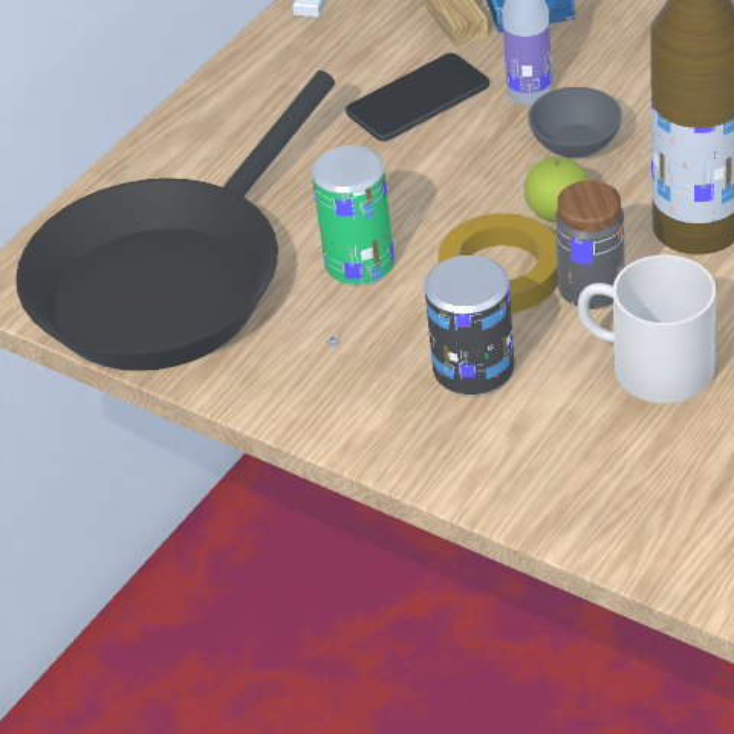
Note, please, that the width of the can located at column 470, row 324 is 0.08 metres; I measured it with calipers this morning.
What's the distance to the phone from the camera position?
Depth: 2.64 metres.
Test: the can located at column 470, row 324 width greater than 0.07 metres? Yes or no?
yes
